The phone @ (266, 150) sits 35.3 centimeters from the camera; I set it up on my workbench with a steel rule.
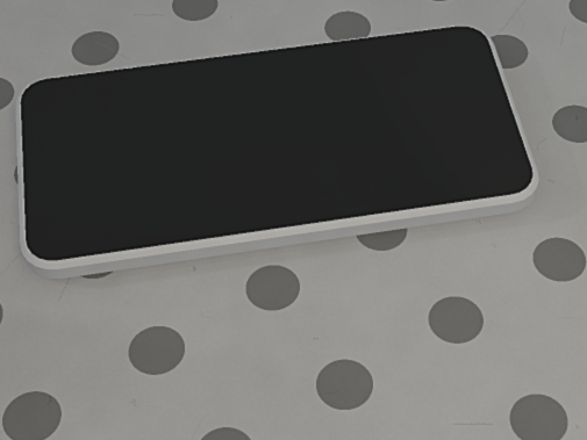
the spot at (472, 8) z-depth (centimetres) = 39.8
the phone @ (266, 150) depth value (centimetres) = 35.3
